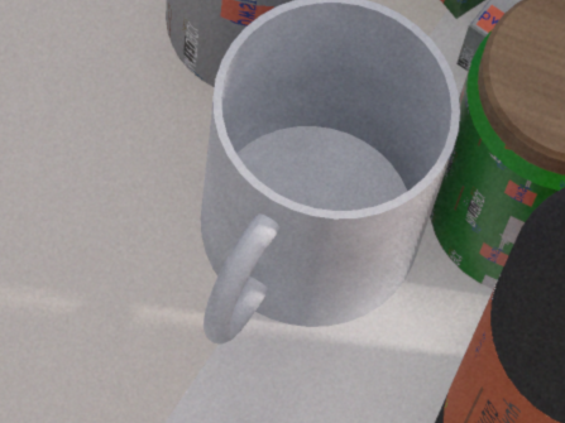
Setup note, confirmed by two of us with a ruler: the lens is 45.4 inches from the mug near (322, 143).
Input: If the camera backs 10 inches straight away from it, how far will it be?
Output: It works out to 55.4 inches.
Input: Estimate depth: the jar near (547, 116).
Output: It's 39.1 inches away.
